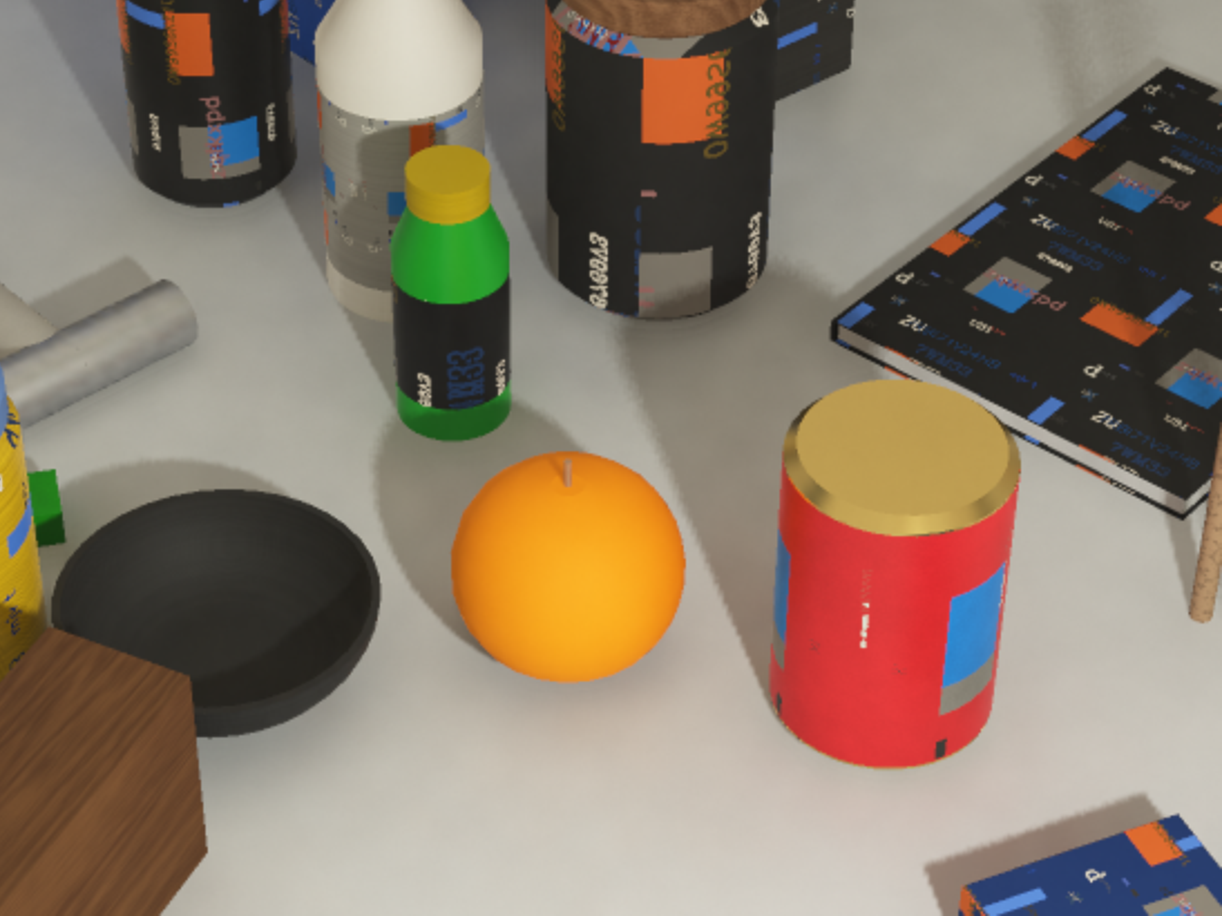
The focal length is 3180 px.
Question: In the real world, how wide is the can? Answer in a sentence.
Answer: Width-wise, the can comes in at 72 millimeters.

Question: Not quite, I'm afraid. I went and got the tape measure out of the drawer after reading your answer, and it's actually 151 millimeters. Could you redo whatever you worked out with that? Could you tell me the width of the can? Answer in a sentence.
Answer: Width-wise, the can comes in at 151 millimeters.

